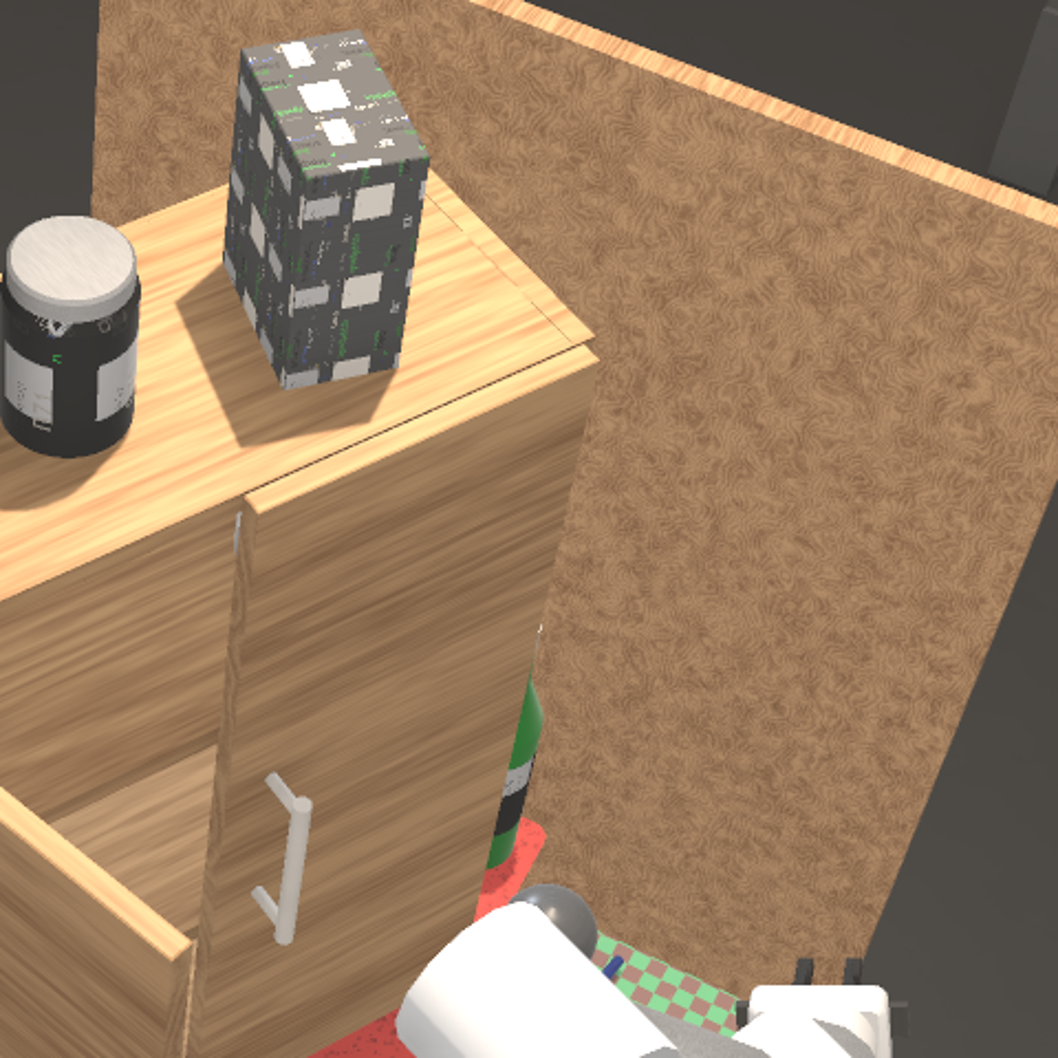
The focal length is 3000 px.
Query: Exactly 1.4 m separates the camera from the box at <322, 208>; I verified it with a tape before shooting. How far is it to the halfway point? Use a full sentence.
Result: Going by the figure you gave, it's 0.7 m.
